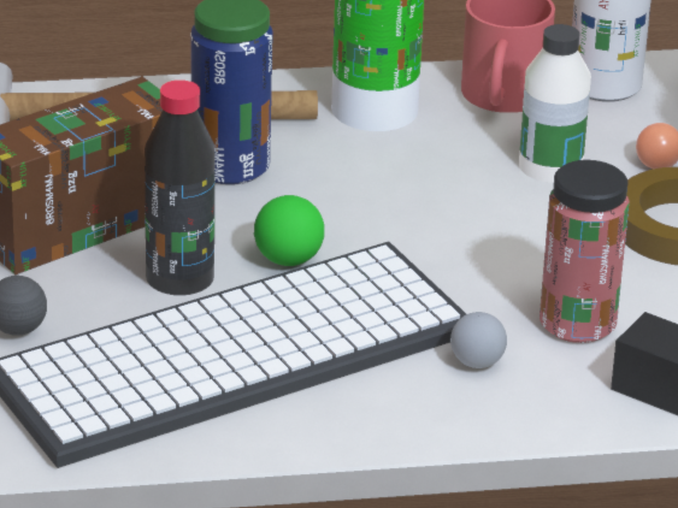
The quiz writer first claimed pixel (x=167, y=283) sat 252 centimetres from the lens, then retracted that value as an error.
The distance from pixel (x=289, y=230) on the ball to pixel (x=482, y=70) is 32 centimetres.
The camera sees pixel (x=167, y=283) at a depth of 223 centimetres.
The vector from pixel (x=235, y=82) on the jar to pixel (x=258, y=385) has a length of 31 centimetres.
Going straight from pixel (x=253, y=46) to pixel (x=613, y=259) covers 36 centimetres.
